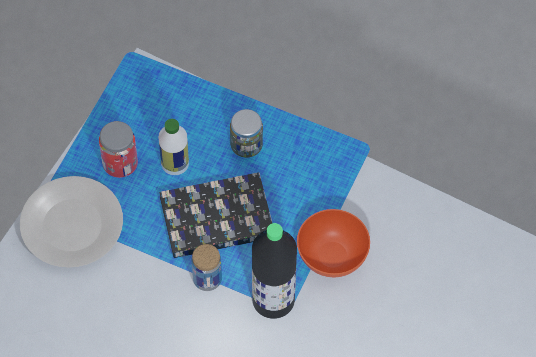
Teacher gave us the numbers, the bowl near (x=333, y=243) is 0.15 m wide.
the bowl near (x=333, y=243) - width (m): 0.15
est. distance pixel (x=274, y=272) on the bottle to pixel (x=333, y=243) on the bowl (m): 0.31
